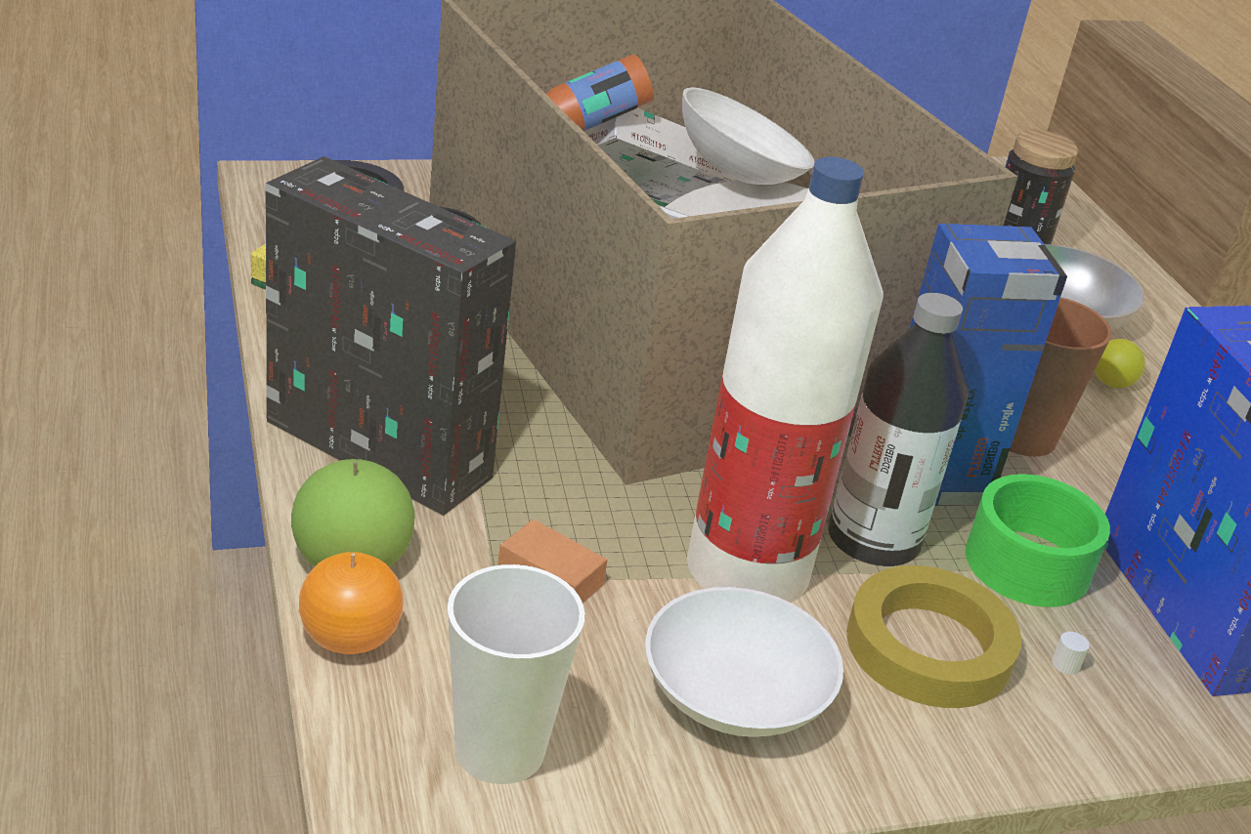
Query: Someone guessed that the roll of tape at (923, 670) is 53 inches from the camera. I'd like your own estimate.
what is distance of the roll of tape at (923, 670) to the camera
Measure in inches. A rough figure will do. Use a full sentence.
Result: The depth at the roll of tape at (923, 670) is 40 inches.
